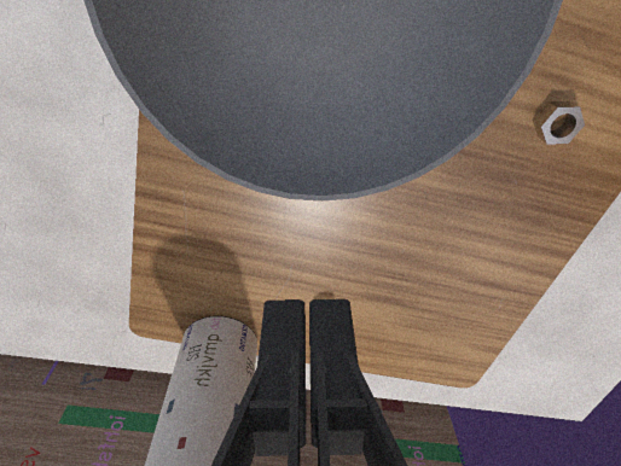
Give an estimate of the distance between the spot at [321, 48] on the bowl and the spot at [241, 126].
Approx. 5.3 cm
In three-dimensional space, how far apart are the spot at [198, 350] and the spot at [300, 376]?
Approx. 20.2 cm
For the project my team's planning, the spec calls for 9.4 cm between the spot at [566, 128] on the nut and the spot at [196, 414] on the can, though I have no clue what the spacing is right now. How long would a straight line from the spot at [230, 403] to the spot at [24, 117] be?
Approx. 19 cm
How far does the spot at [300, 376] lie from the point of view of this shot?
Approx. 8.4 cm
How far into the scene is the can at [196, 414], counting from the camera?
Approx. 23.1 cm
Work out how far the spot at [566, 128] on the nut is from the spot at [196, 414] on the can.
Approx. 24.9 cm
